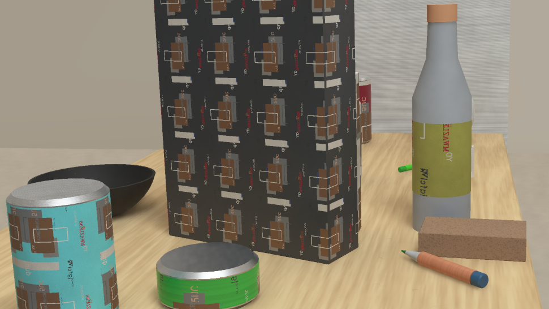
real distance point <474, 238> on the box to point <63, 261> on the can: 14.6 in.
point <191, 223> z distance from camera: 32 in.
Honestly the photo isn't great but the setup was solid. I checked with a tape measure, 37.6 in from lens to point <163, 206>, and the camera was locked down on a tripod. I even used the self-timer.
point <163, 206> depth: 37.6 in.
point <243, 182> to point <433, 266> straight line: 7.8 in.
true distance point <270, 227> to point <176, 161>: 5 in.
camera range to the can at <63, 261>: 21.9 in.
